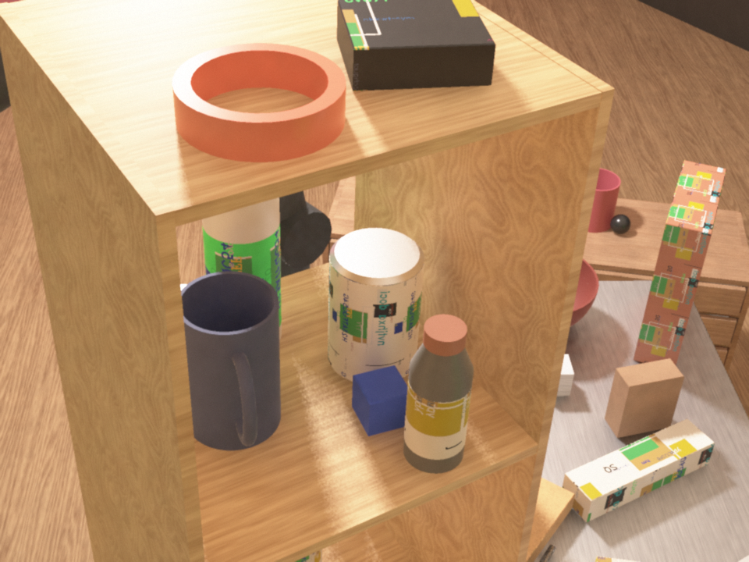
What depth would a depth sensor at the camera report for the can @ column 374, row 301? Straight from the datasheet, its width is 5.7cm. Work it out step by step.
Actual span ≈ 5.7 cm (given)
Edges: (329, 303), (420, 306)
Span in pixels = √((420 - 329)² + (306 - 303)²) = 91 px
Focal length ≈ 1090 px
Distance from the camera = focal length · actual span / span in pixels = 1090 · 5.7 / 91 = 68.3 cm
